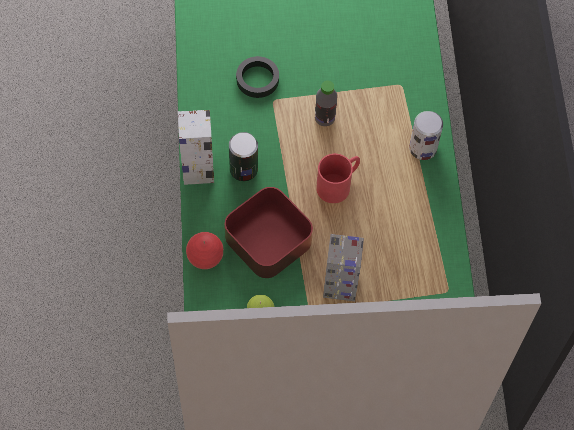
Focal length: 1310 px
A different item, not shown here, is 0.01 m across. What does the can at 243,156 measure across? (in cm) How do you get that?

Depth ≈ 296.1 cm
Opposite edges: (229, 156), (257, 156)
Span in the image = 257 - 229 = 28 px
Real span = depth · span in the image / focal length = 296.1 · 28 / 1310 = 6.3 cm
